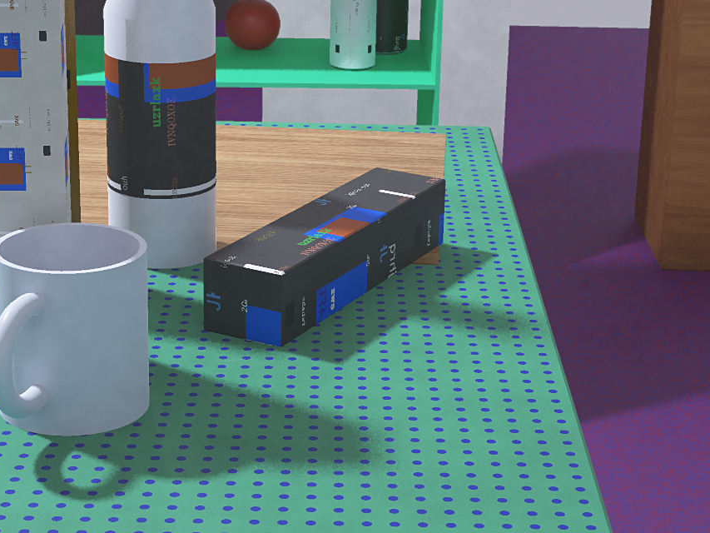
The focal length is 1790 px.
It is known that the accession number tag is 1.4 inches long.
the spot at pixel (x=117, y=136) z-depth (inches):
38.1
